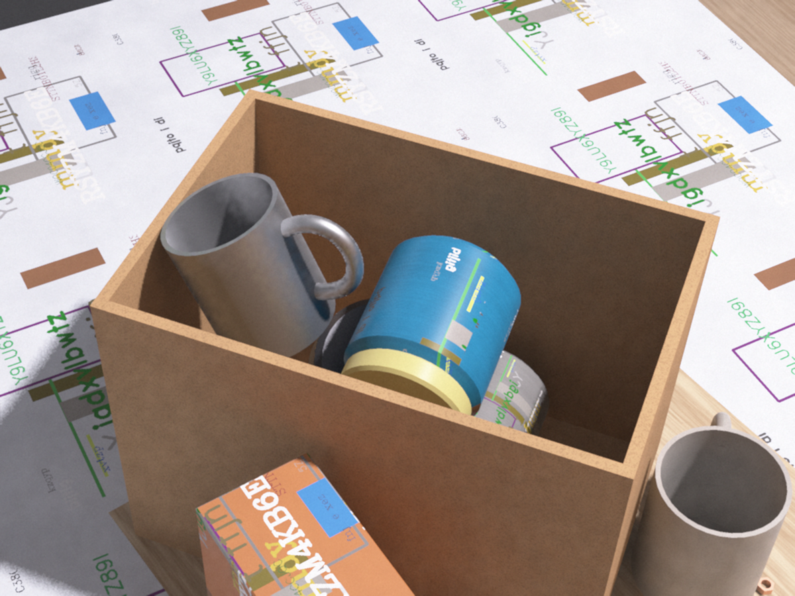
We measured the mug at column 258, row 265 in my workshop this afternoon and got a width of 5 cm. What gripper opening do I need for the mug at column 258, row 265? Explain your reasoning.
Physical span: about 5.0 cm (from the question)
So the width is 5.0 cm.
